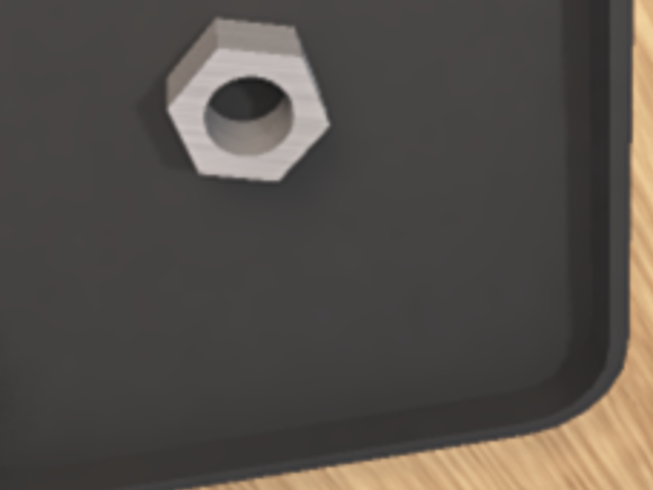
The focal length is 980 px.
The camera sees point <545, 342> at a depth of 29.4 centimetres.
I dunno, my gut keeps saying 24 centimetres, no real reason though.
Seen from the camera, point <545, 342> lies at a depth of 29.4 centimetres.
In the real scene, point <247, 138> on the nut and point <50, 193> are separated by 5.4 centimetres, point to point.
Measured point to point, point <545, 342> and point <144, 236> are 11.9 centimetres apart.
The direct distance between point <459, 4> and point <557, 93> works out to 3.6 centimetres.
